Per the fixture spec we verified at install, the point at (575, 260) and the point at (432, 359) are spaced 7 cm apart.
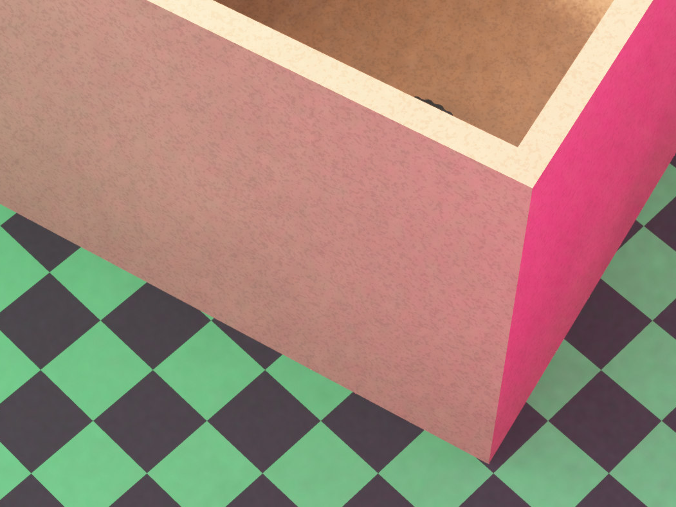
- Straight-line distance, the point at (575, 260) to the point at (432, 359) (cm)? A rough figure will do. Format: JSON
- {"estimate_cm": 7}
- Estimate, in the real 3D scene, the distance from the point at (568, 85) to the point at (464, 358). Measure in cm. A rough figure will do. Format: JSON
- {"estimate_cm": 14}
